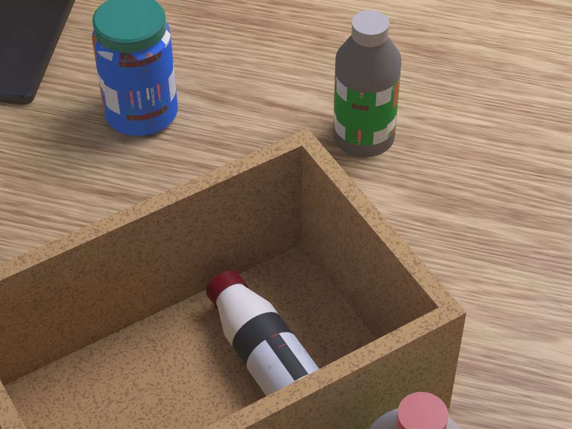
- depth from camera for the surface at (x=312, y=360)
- 91.4 centimeters
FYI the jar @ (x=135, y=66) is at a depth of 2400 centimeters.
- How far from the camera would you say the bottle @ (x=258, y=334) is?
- 91.7 centimeters
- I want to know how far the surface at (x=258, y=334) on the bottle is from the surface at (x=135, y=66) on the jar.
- 26.5 centimeters
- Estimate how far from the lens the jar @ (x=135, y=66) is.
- That 2400 centimeters doesn't fit this picture. I'd estimate 103.9 centimeters.
